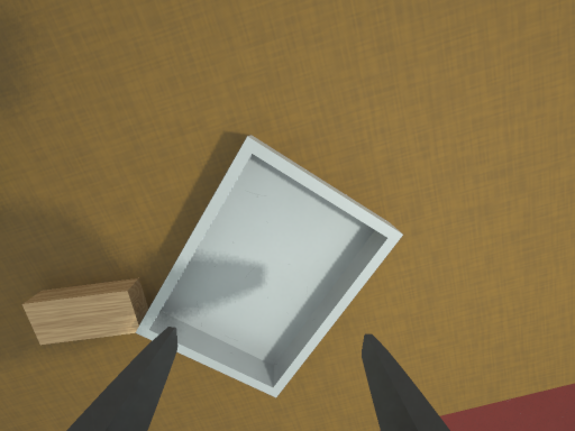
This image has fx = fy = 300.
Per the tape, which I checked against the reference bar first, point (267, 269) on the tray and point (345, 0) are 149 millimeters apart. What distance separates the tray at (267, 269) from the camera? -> roughly 182 millimeters
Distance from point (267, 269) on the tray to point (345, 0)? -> 149 millimeters
